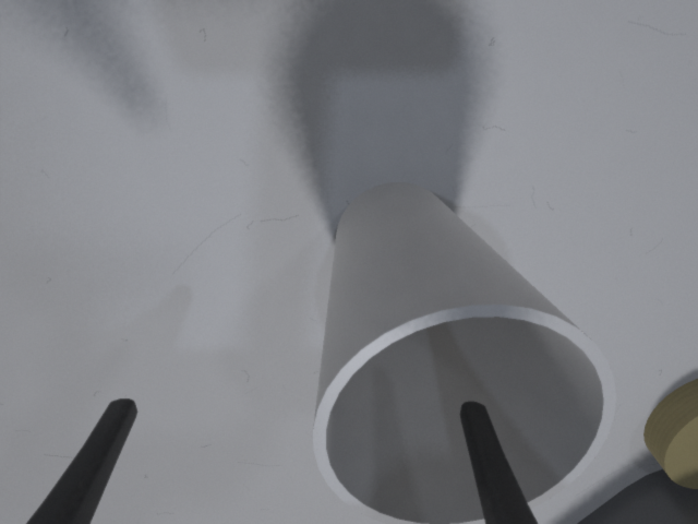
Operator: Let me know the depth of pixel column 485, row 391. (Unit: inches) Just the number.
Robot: 6.5
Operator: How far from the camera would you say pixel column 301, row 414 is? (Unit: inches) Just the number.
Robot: 10.3
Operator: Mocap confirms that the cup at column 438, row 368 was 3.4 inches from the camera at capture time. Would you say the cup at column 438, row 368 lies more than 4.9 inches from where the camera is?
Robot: No
